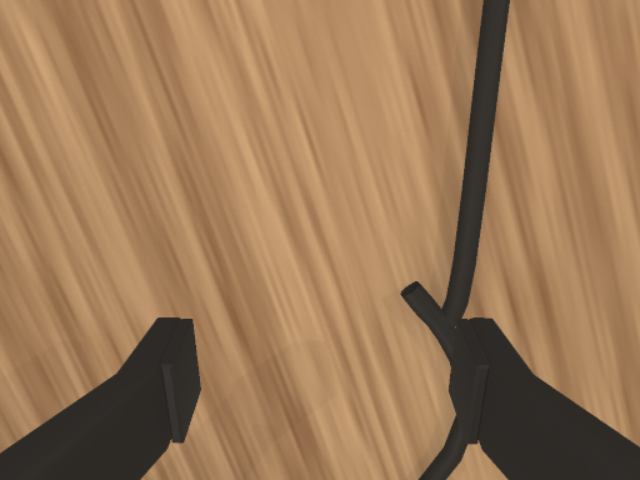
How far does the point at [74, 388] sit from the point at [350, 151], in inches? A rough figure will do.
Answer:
4 inches.
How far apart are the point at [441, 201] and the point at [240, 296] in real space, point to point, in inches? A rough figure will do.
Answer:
2 inches.
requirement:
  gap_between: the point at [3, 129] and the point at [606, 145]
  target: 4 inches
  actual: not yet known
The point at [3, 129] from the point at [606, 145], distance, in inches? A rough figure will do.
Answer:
6 inches.
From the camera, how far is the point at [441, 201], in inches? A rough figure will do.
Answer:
5 inches.
